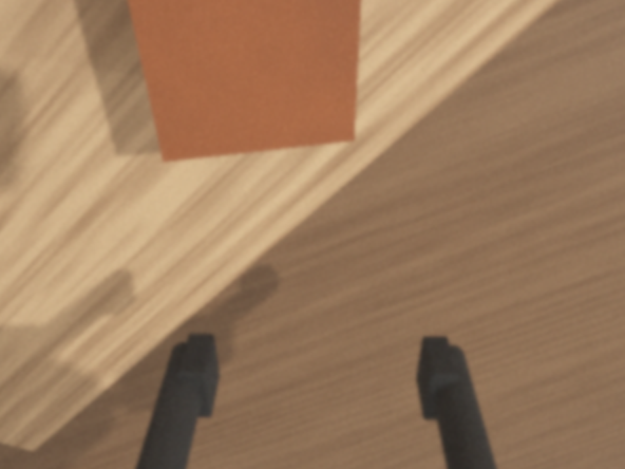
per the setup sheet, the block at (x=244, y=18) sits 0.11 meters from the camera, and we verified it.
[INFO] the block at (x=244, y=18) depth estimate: 0.11 meters
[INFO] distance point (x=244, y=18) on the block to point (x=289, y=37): 0.01 meters
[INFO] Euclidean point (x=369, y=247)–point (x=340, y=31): 0.11 meters
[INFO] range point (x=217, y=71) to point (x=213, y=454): 0.23 meters
